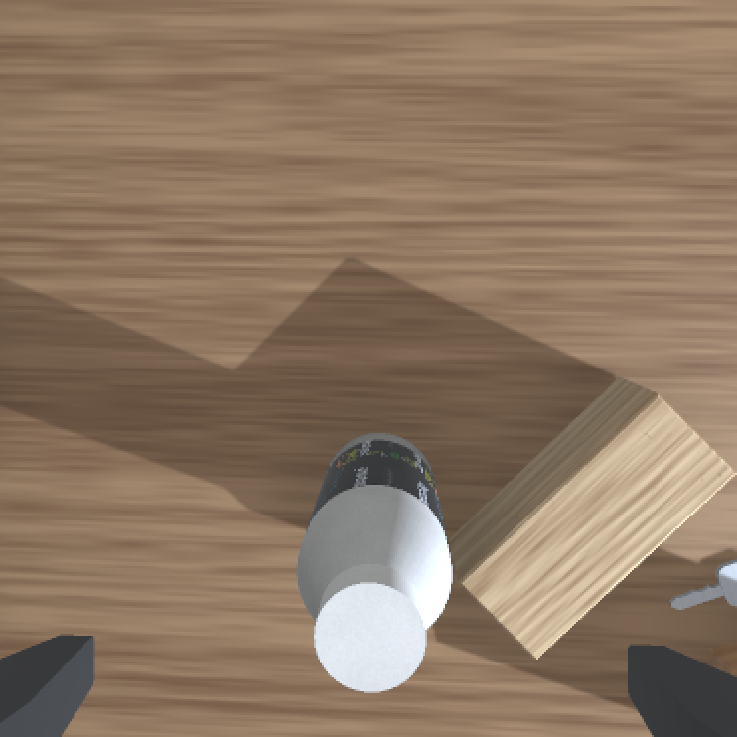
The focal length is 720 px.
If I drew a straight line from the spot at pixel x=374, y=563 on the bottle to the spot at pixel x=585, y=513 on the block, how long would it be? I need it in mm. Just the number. 110
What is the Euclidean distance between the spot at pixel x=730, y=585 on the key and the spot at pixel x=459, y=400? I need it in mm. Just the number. 146
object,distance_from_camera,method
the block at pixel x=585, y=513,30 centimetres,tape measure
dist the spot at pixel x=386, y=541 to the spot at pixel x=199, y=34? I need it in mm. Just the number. 249
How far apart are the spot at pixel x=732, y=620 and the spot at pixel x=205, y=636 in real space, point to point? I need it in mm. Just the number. 255
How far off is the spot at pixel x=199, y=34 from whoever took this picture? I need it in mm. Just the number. 330
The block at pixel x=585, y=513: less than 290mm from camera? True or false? false
